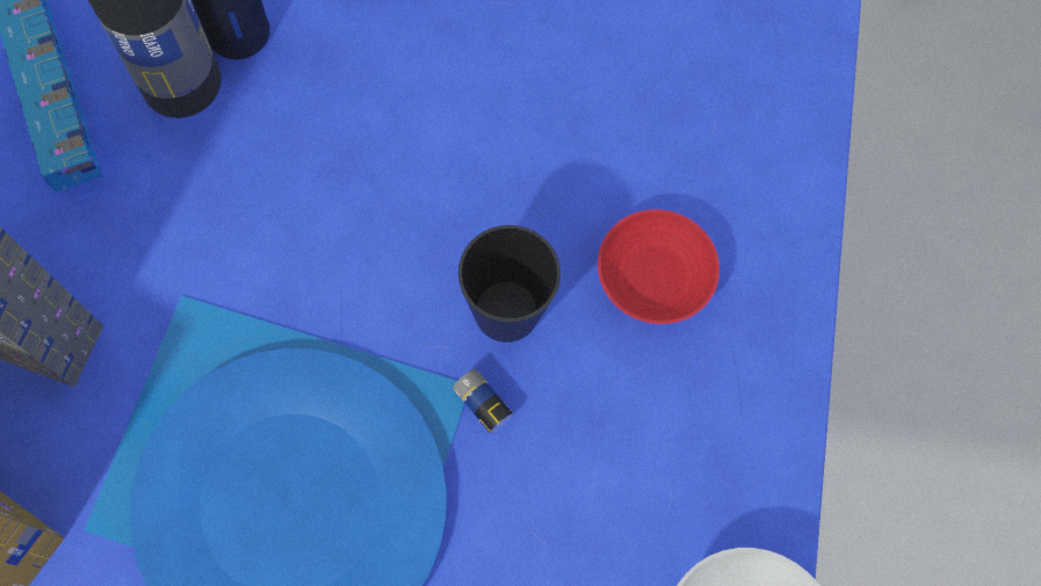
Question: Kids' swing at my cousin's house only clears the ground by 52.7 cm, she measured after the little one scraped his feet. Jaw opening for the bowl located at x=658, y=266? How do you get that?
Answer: Distance ≈ 104.3 cm
Edges: (598, 266), (718, 266)
Size in pixels = 718 - 598 = 120 px
Focal length ≈ 1200 px
Real size = distance * size in pixels / focal length = 104.3 * 120 / 1200 = 10.4 cm
